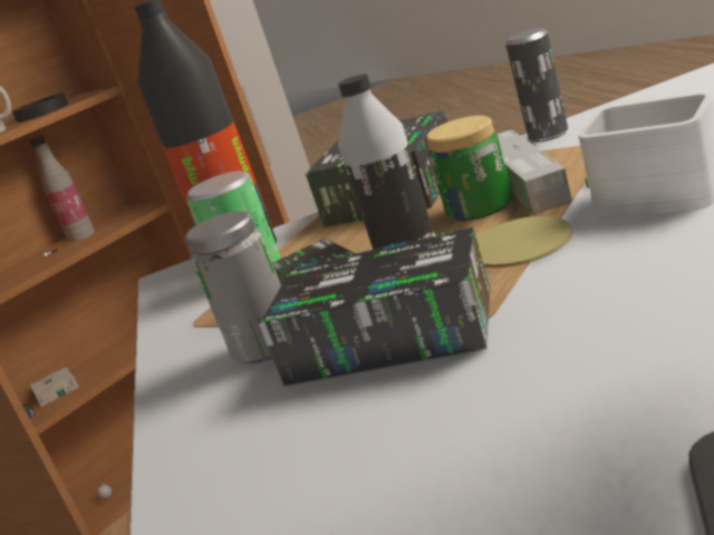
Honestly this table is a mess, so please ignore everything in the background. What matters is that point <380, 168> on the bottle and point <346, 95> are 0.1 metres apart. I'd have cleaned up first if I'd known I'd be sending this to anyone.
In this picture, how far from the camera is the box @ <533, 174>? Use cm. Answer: 113.4
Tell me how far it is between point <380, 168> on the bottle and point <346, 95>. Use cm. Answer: 10
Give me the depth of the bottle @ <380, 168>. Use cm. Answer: 106.8
